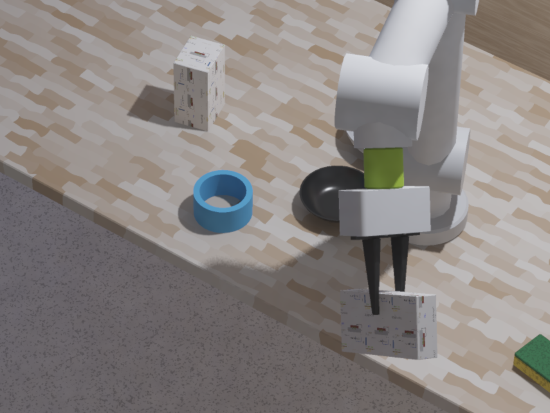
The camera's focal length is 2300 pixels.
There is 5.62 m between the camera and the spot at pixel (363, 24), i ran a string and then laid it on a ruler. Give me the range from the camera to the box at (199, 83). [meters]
5.25 m
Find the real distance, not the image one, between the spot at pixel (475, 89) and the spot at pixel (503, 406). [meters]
0.97 m
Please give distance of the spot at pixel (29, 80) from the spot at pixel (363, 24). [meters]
0.83 m
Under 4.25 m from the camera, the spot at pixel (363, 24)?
No
